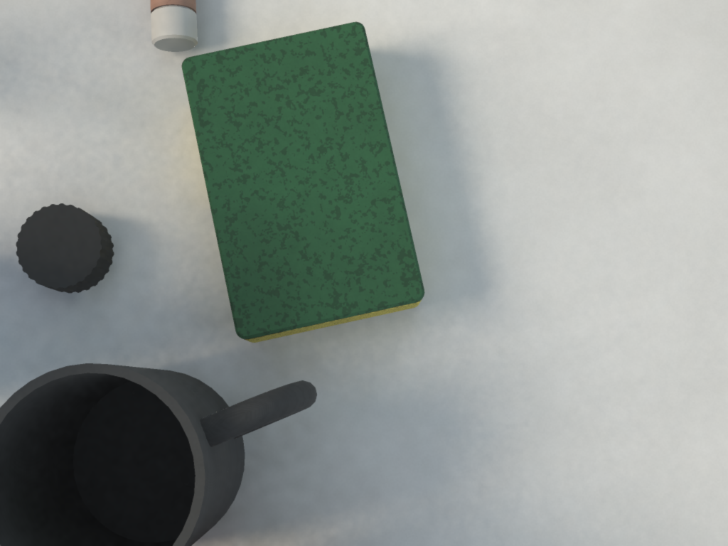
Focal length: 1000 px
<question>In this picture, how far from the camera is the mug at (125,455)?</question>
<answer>15.8 in.</answer>
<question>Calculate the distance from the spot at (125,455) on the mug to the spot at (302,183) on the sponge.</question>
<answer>5.1 in.</answer>
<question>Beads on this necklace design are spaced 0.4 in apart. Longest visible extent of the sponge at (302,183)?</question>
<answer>4.5 in.</answer>
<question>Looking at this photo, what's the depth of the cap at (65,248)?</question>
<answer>15.6 in.</answer>
